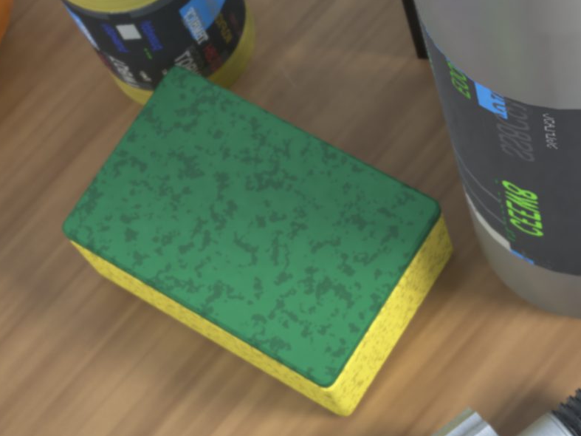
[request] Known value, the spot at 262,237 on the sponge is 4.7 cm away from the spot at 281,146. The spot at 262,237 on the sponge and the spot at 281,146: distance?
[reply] 4.7 cm
